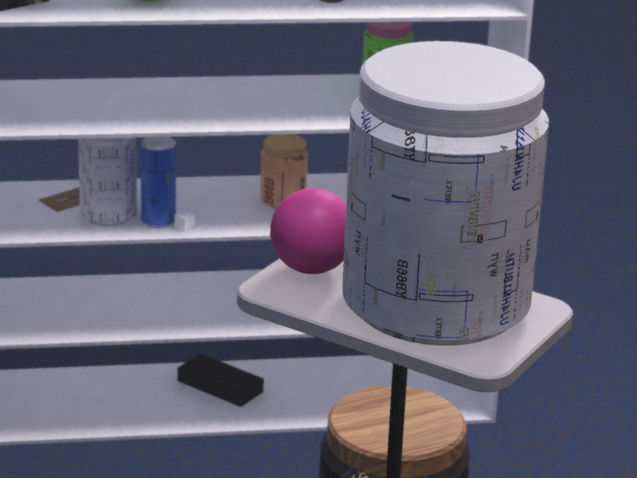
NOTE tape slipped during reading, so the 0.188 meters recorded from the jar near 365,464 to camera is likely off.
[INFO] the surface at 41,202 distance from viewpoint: 2.784 meters.
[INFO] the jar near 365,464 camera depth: 0.98 meters.
